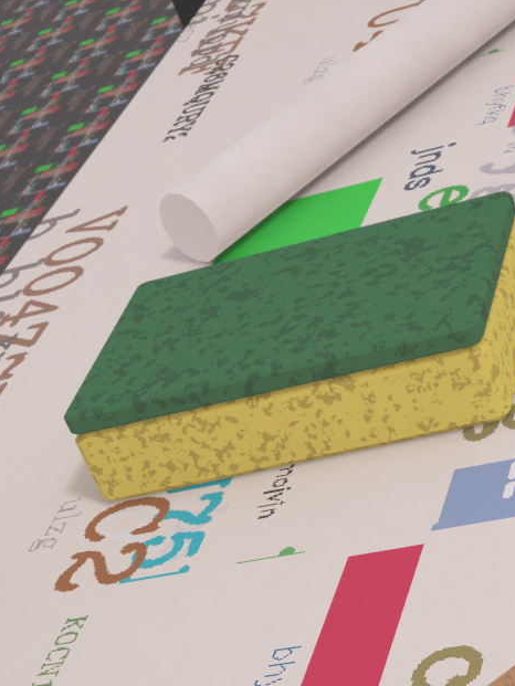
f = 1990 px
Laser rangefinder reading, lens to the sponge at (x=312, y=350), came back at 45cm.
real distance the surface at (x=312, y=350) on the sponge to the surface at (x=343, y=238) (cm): 6
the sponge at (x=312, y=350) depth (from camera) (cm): 45
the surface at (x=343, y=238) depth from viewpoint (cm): 50
